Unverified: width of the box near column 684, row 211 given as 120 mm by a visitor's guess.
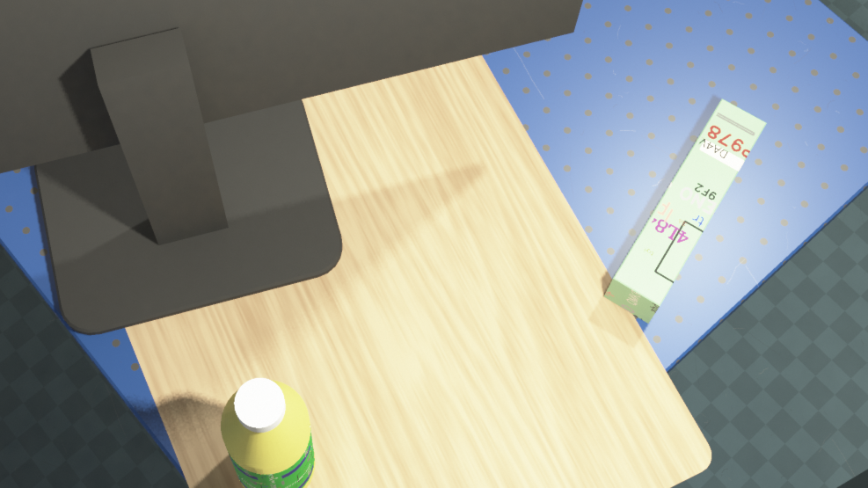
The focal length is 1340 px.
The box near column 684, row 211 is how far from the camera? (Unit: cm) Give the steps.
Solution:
Real size ≈ 3.8 cm
Opposite edges: (663, 196), (707, 223)
Size in pixels = √((707 - 663)² + (223 - 196)²) = 52 px
Depth = focal length · real size / size in pixels = 1340 · 3.8 / 52 = 97.9 cm
